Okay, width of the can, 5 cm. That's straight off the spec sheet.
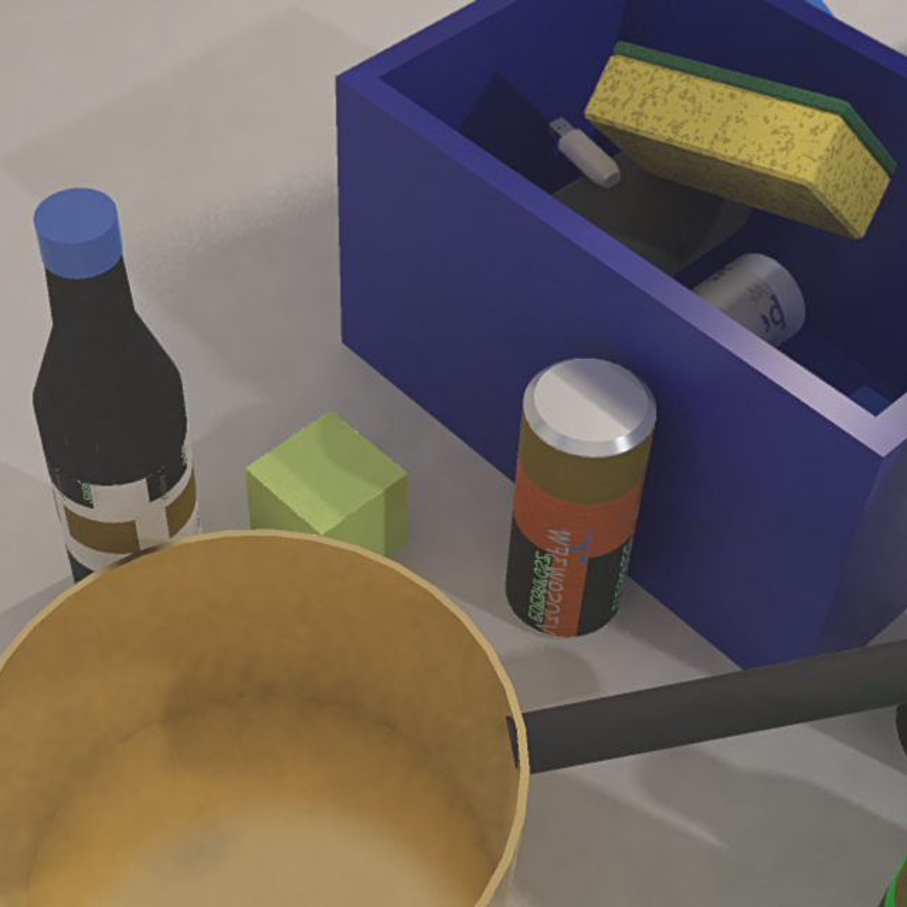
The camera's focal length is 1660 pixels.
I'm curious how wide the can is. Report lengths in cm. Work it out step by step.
Physical size ≈ 5.0 cm (given)
So the width is 5.0 cm.
